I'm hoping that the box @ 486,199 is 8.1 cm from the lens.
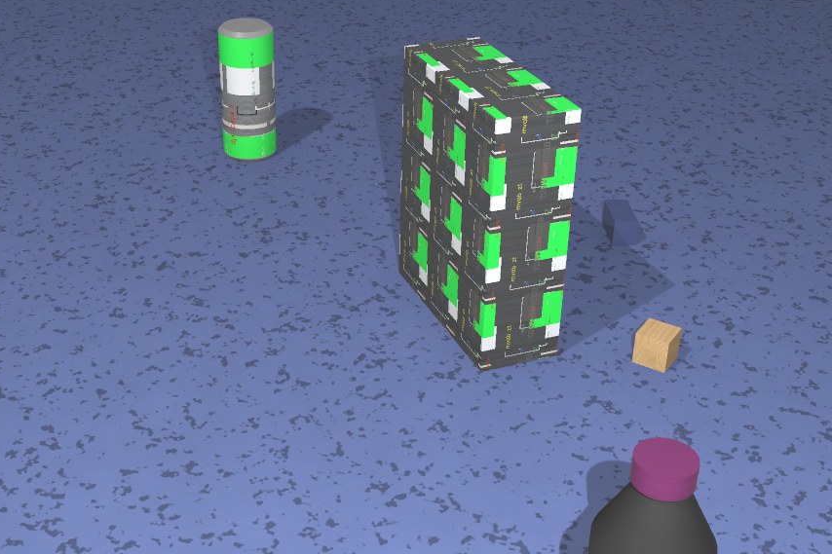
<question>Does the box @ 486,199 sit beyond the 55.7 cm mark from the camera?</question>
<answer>Yes.</answer>
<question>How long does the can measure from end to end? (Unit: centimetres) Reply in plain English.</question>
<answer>The true length of the can, not its pixel size, is 14 cm.</answer>
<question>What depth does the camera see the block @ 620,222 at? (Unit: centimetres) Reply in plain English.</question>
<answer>The depth of the block @ 620,222 is 106 cm.</answer>
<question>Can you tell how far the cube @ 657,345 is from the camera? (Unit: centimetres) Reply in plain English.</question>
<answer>Seen from the camera, the cube @ 657,345 lies at a depth of 89.1 cm.</answer>
